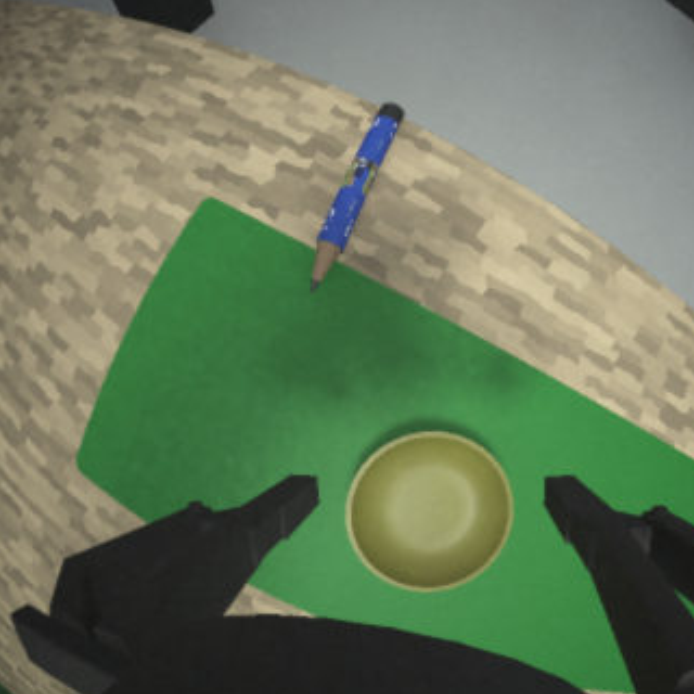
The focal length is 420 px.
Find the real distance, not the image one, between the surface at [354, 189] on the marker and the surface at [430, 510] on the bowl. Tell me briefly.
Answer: Just about 20.9 centimetres.
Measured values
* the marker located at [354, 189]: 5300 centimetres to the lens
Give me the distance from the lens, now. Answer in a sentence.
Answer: I think there's been a mix-up: it looks like 25.7 centimetres, not 5300 centimetres.
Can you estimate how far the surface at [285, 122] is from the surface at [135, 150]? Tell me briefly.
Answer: 12.7 centimetres or so.
